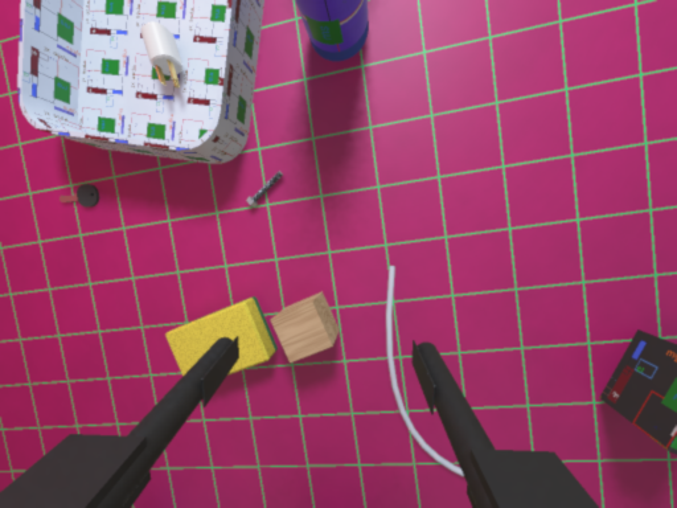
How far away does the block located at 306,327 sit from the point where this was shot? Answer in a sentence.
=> It's roughly 25.5 cm from the lens.
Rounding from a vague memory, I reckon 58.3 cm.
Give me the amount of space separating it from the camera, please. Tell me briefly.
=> Estimated at 25.5 cm.
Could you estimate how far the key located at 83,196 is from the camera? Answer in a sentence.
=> The camera is 31.9 cm from the key located at 83,196.
